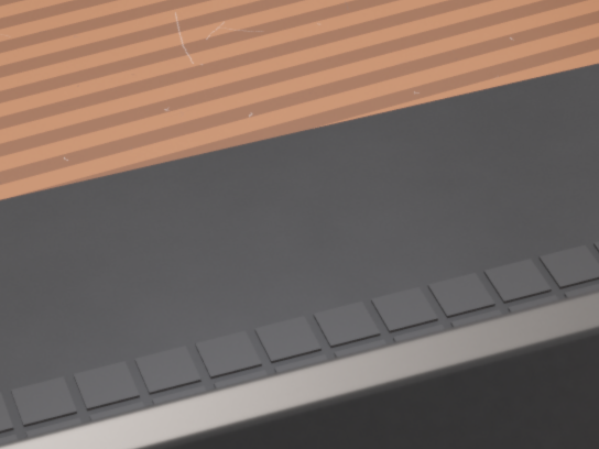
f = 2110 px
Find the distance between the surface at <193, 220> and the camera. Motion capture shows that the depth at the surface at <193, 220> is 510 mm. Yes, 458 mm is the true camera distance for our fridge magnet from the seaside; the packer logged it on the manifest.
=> The depth is 510 mm.
